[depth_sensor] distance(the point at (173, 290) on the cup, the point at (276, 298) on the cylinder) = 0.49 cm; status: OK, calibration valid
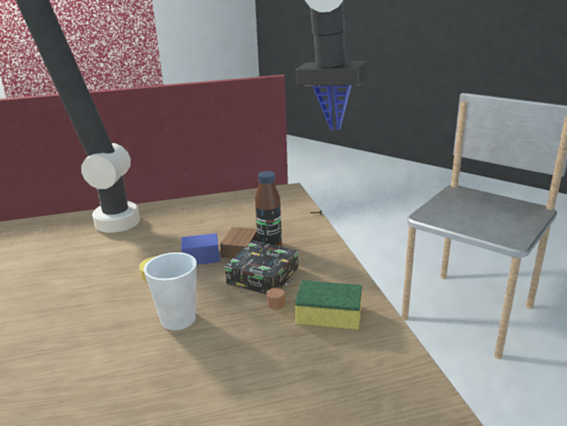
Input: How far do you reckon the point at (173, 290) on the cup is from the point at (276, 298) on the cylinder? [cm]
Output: That 0.49 cm doesn't fit this picture. I'd estimate 16.3 cm.
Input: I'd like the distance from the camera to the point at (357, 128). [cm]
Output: Roughly 397.7 cm
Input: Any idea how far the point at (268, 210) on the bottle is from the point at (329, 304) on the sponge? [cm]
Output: Roughly 25.1 cm
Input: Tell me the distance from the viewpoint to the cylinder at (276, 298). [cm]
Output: Roughly 81.8 cm
